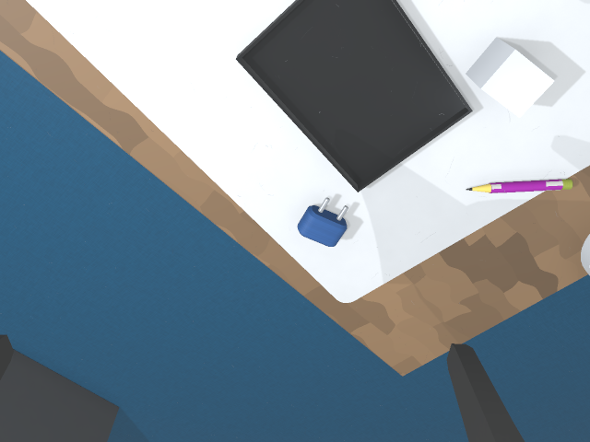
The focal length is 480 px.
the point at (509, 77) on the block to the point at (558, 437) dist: 96.3 inches
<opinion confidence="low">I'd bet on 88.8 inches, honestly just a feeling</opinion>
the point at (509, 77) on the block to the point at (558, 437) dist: 96.3 inches
